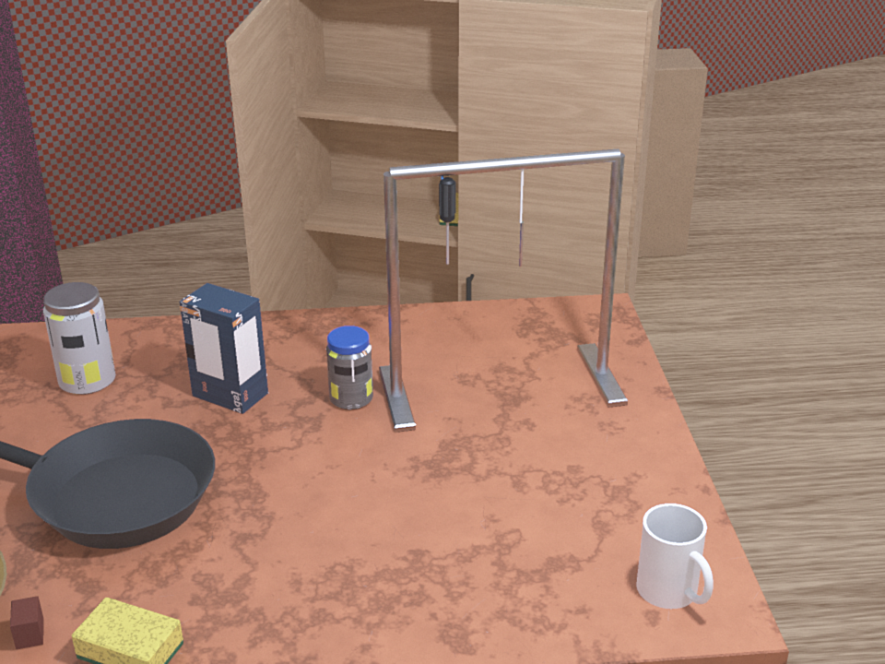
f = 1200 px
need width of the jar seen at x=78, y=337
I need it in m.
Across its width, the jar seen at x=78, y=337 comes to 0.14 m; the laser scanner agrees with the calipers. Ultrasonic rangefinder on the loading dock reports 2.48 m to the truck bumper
0.14

